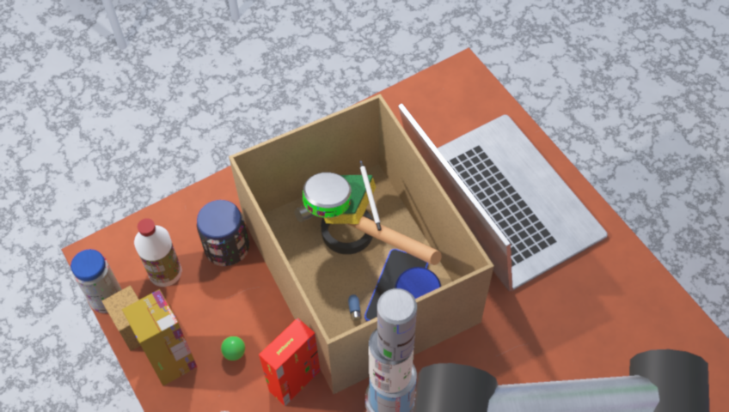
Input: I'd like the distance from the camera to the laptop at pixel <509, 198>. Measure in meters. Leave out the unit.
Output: 1.84
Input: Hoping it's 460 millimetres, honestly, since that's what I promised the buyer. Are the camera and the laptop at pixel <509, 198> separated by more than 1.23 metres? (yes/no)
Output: Yes
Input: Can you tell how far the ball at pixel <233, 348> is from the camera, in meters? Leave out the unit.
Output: 1.65
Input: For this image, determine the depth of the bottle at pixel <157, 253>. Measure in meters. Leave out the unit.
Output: 1.66
